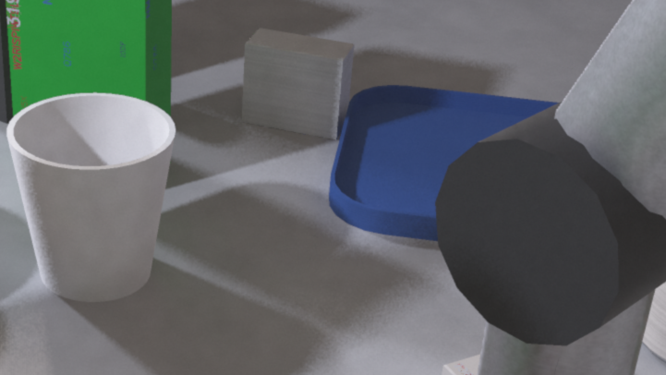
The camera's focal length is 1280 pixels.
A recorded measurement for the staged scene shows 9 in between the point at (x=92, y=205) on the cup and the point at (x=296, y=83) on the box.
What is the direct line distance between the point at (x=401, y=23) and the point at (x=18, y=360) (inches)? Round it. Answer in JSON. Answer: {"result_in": 19}
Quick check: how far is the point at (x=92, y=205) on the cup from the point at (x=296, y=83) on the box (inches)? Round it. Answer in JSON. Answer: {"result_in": 9}
